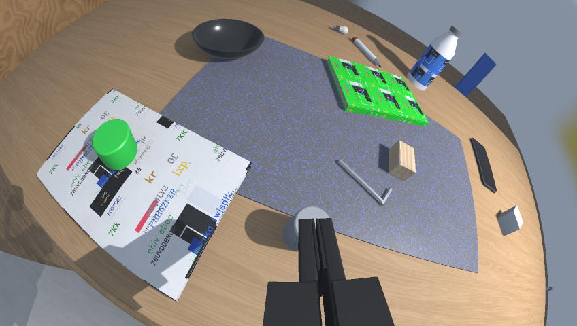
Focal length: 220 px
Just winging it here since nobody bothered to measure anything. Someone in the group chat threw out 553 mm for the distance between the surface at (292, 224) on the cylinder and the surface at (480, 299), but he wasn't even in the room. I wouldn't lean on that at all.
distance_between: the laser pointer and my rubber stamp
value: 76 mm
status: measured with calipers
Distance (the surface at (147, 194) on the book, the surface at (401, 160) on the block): 289 mm
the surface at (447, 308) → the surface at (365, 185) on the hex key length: 212 mm
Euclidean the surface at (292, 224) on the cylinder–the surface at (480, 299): 352 mm
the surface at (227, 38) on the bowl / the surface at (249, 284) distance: 364 mm
